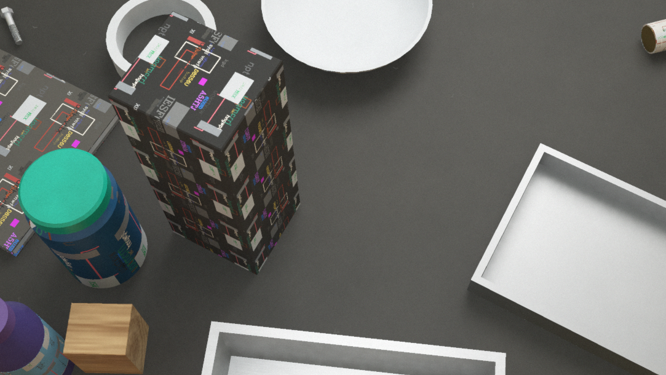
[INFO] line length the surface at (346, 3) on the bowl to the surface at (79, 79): 0.241 meters.
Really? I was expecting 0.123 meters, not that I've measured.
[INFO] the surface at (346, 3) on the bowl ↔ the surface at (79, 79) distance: 0.241 meters.
